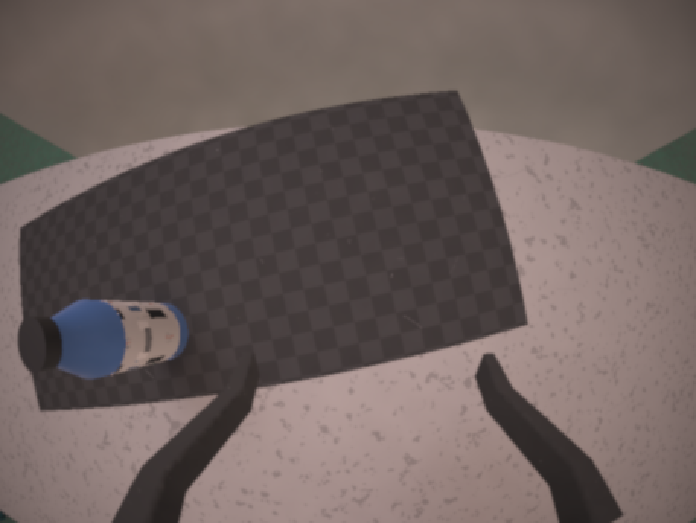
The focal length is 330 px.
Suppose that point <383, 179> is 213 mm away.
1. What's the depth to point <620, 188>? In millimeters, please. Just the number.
214
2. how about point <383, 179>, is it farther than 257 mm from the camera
Nope
